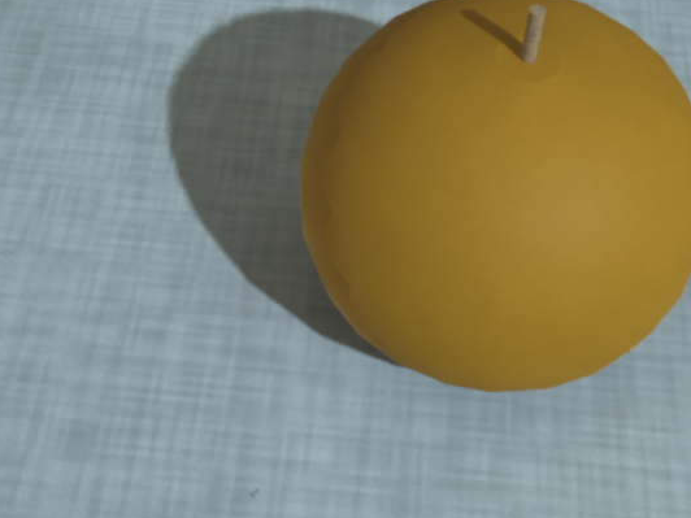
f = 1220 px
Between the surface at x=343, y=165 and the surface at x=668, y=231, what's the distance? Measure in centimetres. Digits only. 5.3
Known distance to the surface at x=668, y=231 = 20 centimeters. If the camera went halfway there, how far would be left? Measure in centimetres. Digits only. 10
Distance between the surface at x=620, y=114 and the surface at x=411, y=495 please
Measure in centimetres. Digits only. 8.2
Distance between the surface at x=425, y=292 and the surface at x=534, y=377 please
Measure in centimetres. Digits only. 2.7
